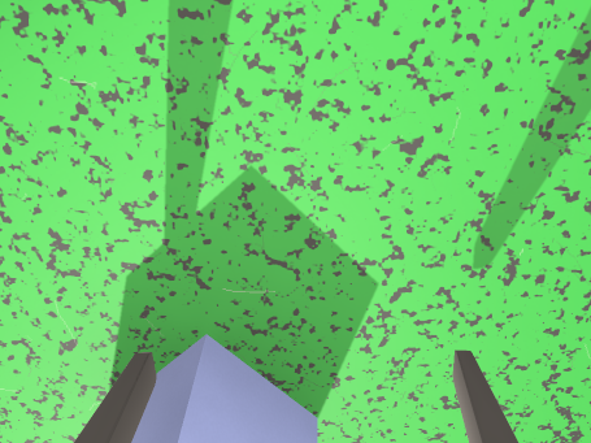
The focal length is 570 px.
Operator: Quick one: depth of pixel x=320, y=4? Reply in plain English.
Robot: It's roughly 113 millimetres from the lens.
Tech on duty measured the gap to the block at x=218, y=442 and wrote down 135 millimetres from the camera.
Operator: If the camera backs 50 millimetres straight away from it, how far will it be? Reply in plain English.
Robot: That would be 185 millimetres.
